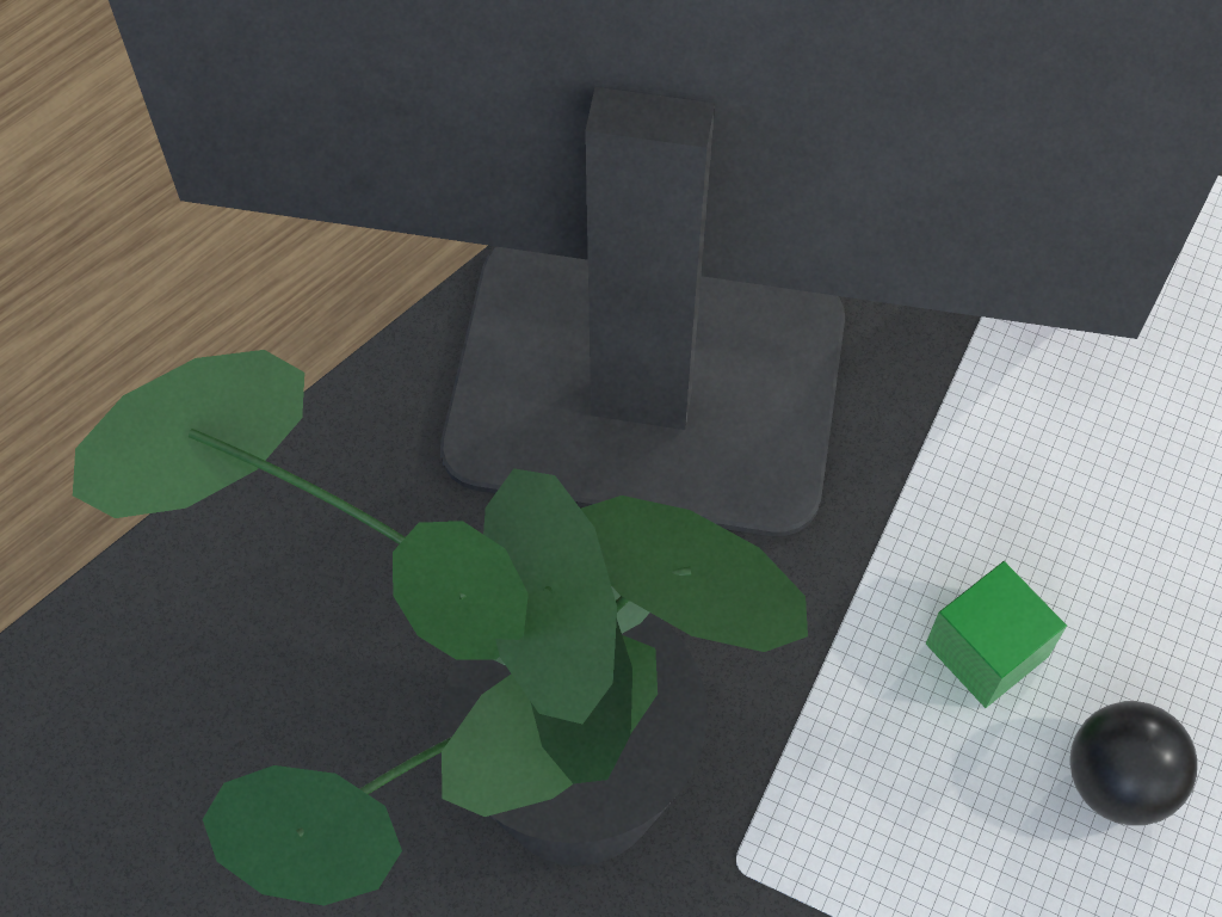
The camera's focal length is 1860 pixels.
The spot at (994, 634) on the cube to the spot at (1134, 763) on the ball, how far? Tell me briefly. ~9.6 cm
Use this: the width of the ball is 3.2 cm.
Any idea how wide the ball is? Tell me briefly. 3.2 cm, going by the figure you gave.
